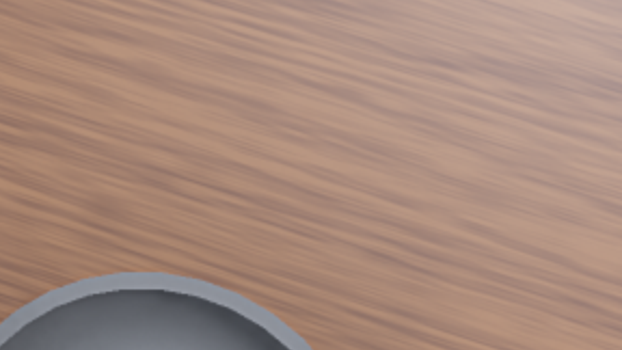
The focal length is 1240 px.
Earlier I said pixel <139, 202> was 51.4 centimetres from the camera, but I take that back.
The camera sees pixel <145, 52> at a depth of 23.4 centimetres.
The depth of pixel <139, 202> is 23.8 centimetres.
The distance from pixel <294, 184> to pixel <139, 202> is 3 centimetres.
